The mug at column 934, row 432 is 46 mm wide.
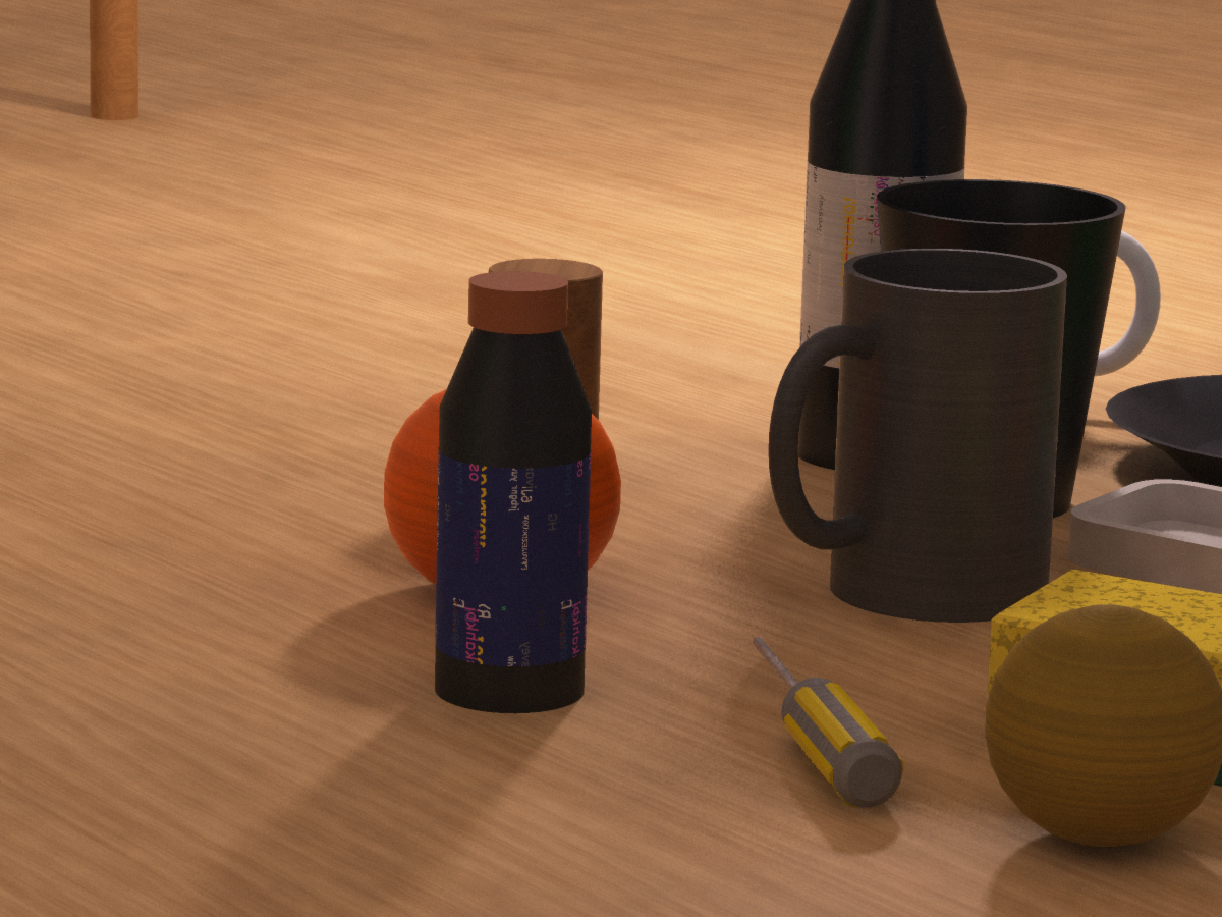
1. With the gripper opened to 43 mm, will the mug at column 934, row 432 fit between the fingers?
no
